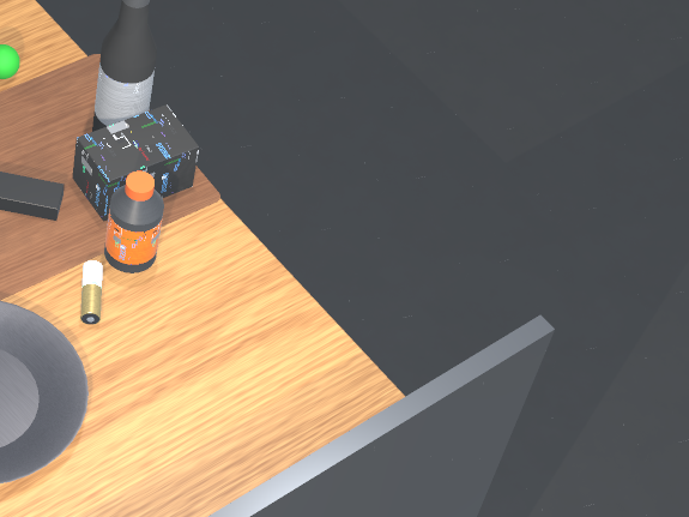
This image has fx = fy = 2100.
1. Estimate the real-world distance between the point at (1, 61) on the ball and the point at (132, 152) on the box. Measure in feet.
approximately 0.7 feet
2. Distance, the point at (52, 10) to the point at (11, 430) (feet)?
approximately 4.8 feet
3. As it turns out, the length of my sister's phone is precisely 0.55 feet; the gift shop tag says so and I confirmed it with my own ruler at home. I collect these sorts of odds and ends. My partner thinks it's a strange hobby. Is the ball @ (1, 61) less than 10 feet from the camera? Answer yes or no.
yes
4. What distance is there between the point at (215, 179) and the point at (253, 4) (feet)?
approximately 1.3 feet
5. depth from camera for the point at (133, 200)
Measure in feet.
approximately 7.1 feet
